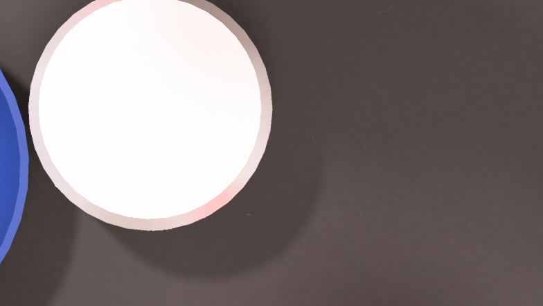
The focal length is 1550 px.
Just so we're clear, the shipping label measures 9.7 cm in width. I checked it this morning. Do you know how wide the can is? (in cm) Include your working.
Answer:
Distance ~ 53.9 cm
Endpoints: (64, 195), (236, 22)
Span in the image = sqrt((236 - 64)**2 + (195 - 22)**2) = 244 px
Actual span = distance * span in the image / focal length = 53.9 * 244 / 1550 = 8.5 cm
